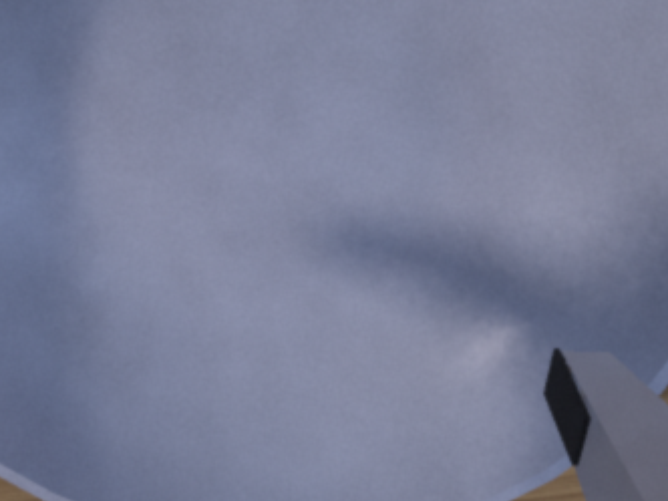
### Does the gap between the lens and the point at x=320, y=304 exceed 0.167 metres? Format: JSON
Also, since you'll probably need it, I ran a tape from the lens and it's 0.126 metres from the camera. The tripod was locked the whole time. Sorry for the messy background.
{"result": false}

